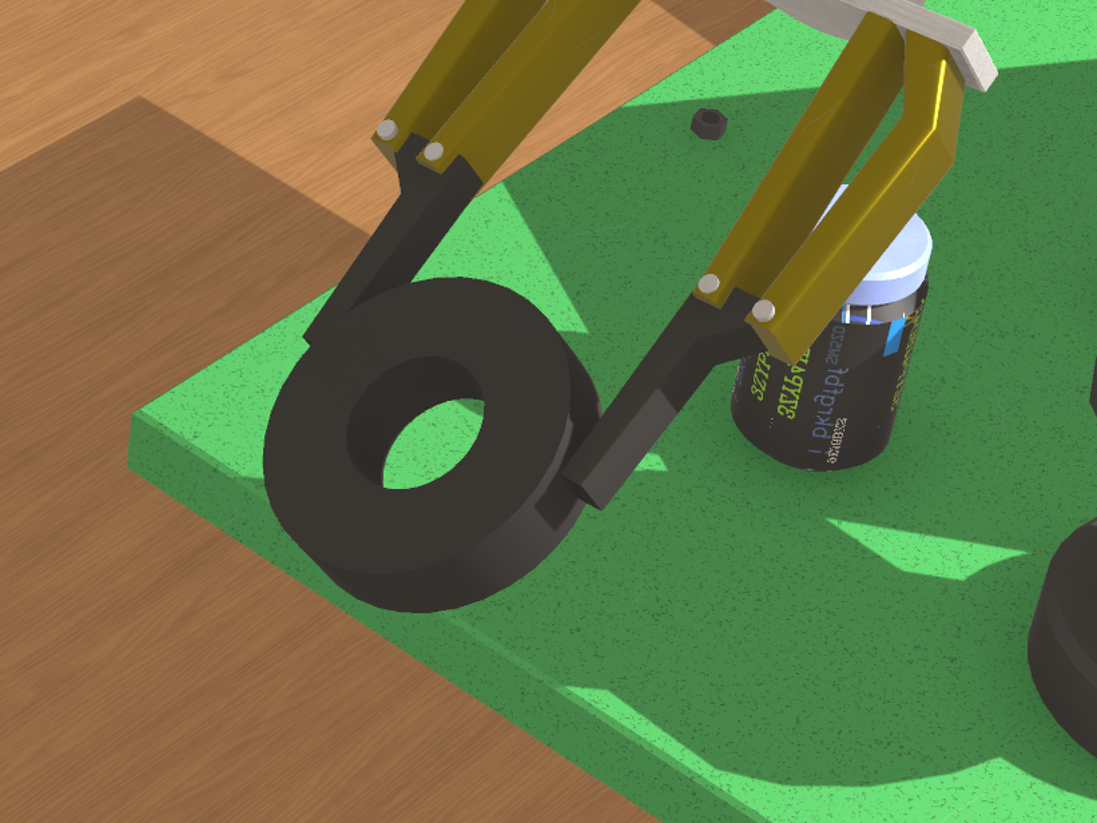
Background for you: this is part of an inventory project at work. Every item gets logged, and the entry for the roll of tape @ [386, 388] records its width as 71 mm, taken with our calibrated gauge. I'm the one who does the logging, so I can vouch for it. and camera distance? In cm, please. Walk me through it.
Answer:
Real size: about 7.1 cm, as given
Edge pixels: (316, 563), (553, 326)
Size in the image = sqrt((553 - 316)^2 + (563 - 326)^2) = 335 px
Focal length: about 3750 px
Depth = focal length * real size / size in the image = 3750 * 7.1 / 335 = 79.5 cm
